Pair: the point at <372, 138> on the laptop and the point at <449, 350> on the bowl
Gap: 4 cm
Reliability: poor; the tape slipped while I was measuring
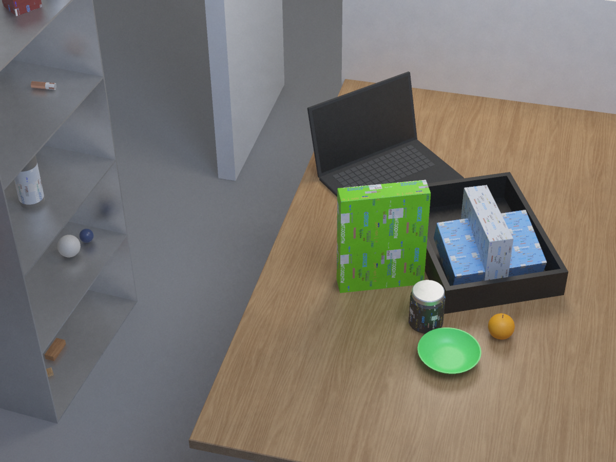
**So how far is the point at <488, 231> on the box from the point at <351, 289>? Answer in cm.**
~35 cm

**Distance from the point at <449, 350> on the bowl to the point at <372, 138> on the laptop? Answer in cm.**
~77 cm

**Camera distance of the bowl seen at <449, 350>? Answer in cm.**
~252 cm

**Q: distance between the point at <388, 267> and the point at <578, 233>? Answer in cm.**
~54 cm

